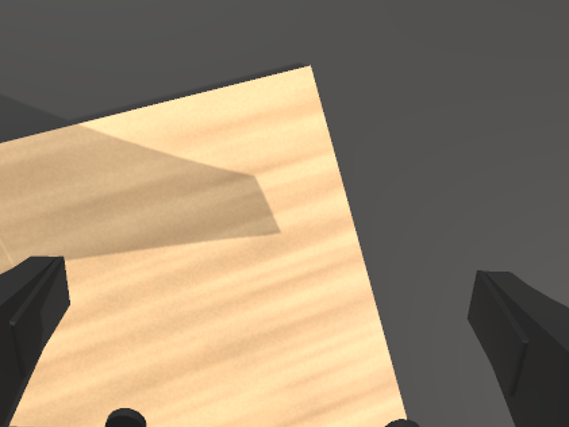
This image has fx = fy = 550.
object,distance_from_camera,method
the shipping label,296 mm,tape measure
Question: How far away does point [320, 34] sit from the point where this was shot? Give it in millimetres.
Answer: 148 mm

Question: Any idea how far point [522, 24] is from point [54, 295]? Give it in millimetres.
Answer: 147 mm

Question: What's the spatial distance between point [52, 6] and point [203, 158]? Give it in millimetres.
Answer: 51 mm

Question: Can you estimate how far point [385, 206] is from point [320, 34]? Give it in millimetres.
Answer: 50 mm

